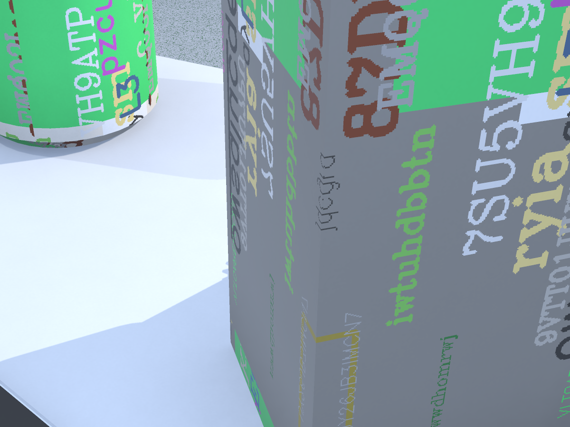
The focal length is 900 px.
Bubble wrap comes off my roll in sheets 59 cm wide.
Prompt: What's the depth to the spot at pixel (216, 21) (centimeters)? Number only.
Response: 290.9

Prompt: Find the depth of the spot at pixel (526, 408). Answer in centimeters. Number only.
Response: 20.9

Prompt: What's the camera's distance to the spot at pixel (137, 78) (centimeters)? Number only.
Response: 35.9

